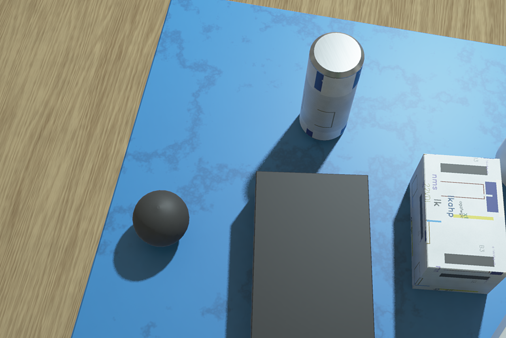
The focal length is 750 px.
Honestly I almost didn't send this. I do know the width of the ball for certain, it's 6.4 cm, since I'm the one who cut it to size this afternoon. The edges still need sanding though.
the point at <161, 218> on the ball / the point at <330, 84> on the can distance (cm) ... 24.1
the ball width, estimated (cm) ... 6.4
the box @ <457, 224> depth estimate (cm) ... 82.5
